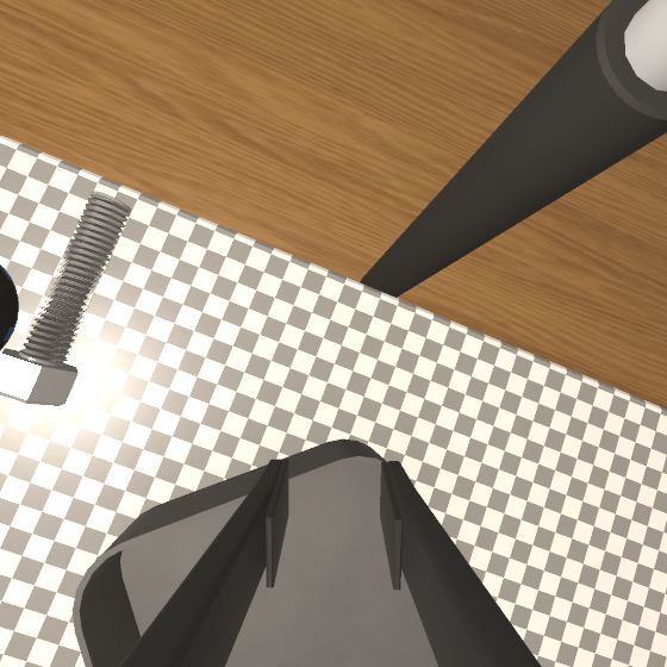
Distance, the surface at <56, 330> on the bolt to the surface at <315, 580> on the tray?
Roughly 18 centimetres
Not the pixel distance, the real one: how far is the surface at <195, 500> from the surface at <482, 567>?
Roughly 16 centimetres
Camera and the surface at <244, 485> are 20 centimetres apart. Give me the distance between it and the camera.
20 centimetres
